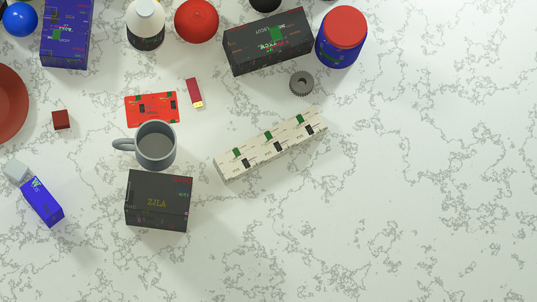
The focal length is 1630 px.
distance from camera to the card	266 cm
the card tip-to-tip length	9 cm
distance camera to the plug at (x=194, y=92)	267 cm
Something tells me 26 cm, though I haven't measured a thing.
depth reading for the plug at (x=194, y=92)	267 cm
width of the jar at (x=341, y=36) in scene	7 cm
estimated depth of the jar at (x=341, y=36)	258 cm
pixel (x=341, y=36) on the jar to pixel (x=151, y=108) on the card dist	34 cm
